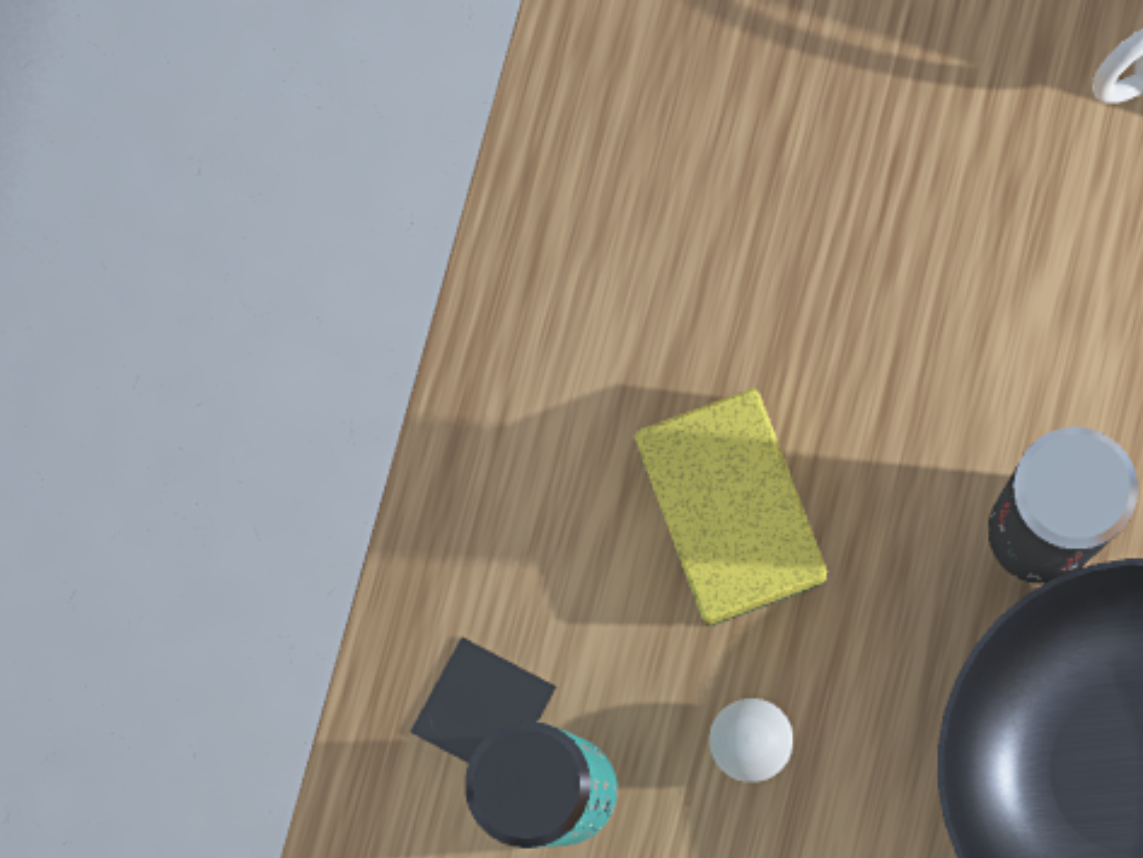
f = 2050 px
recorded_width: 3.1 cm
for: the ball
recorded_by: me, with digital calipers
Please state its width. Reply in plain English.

No need to estimate: it's 3.1 cm.

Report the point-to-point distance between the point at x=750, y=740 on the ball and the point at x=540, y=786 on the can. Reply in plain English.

Straight line: 10.7 cm.

